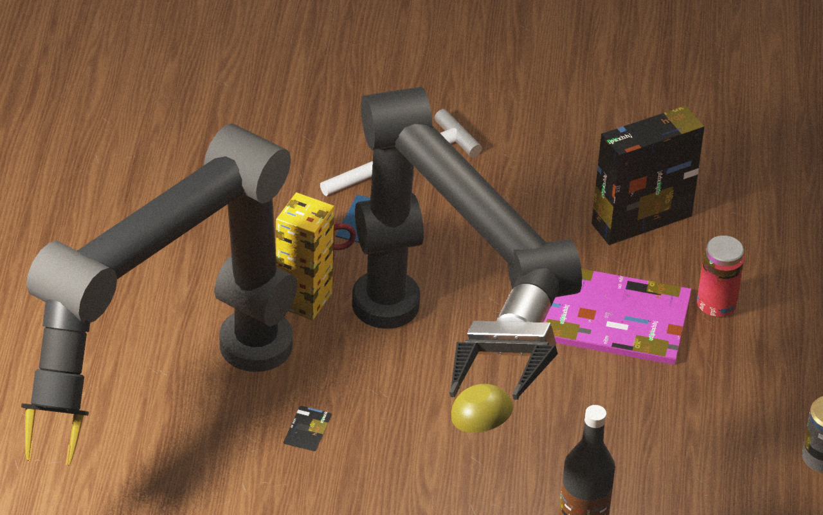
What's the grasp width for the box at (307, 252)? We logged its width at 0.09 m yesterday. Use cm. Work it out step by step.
Real size = 9.0 cm, as given
No estimate is needed, so the answer is 9.0 cm.
